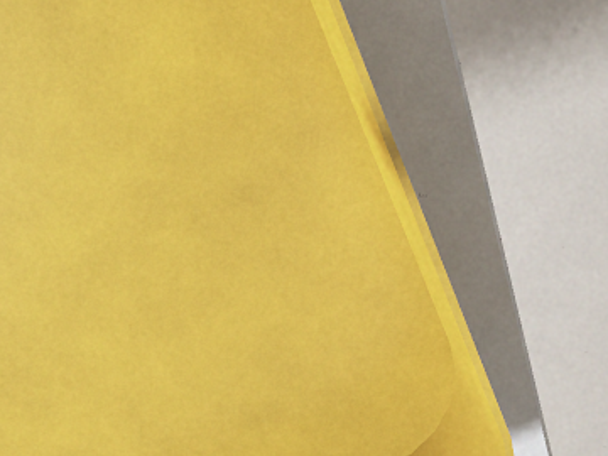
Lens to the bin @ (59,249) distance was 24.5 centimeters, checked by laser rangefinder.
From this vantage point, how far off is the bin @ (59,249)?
24.5 centimeters

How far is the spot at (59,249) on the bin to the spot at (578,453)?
116.2 centimeters

